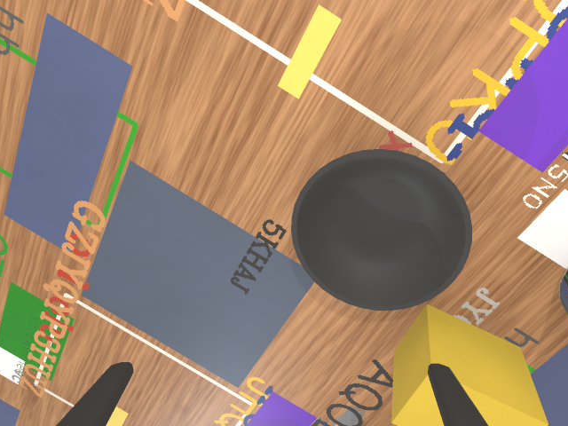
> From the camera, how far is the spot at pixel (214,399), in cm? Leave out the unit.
32.2
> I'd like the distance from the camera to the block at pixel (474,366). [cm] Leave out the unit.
20.5
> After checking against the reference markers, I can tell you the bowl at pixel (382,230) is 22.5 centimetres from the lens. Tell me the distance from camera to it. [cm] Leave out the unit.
22.5
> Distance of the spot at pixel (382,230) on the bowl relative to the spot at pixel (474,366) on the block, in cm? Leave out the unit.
8.5
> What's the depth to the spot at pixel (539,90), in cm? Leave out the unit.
18.1
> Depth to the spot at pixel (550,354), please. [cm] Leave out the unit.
23.1
